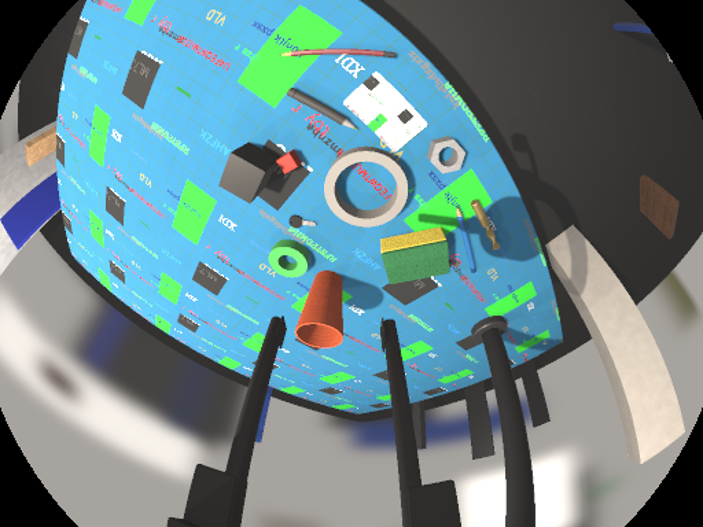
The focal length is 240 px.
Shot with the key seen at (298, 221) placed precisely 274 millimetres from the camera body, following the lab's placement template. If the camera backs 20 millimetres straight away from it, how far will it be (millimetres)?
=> 294
